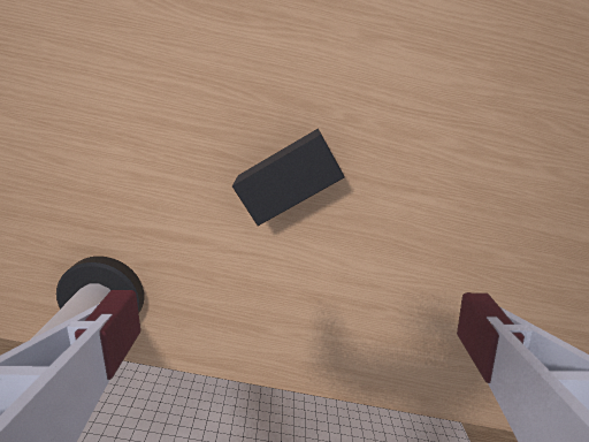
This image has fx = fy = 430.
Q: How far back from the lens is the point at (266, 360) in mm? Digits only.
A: 514
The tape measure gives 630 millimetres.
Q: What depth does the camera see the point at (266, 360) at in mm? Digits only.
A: 630
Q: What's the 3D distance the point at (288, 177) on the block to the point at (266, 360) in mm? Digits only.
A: 297
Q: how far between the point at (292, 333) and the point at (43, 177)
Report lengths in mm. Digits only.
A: 389
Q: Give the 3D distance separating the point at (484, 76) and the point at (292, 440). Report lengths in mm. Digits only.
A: 814
